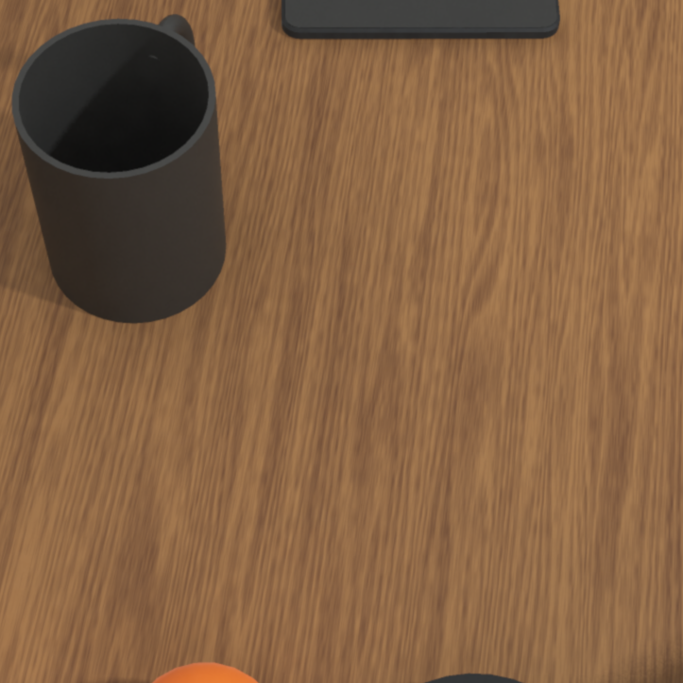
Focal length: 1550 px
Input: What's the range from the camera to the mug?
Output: 74 centimeters
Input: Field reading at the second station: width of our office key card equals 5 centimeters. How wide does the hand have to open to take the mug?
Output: 8 centimeters
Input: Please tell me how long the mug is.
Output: 14 centimeters
